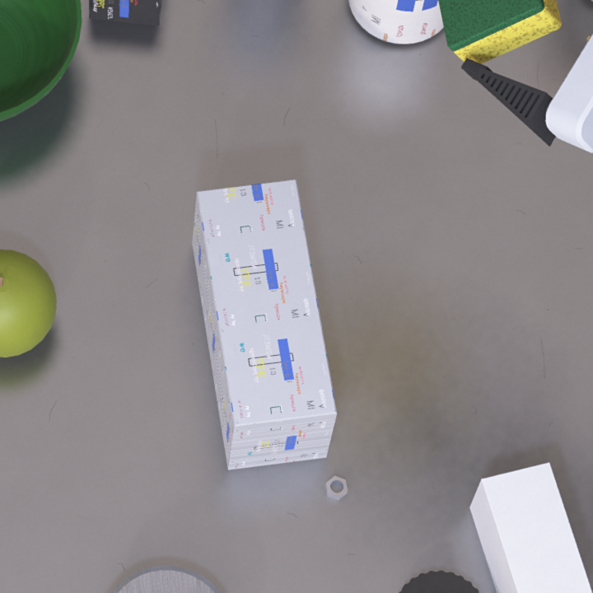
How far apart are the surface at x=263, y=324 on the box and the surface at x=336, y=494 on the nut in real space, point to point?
13 cm

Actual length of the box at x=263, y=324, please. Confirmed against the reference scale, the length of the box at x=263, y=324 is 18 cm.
18 cm

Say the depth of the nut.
185 cm

